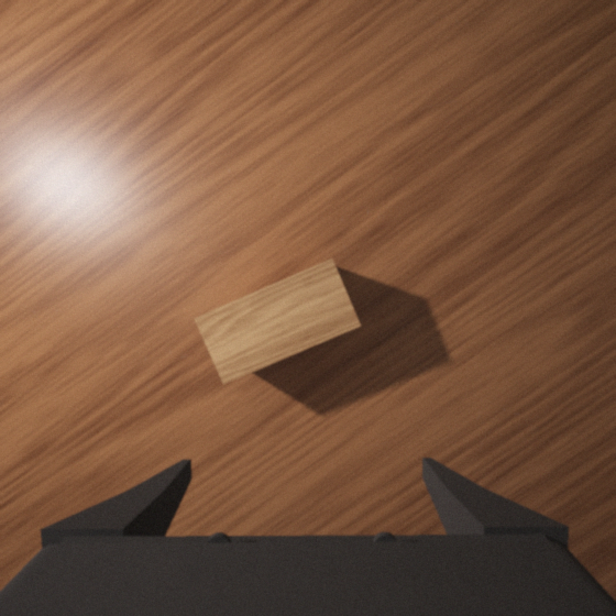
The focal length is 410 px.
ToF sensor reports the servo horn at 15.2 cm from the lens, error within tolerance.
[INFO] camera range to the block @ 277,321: 30.4 cm
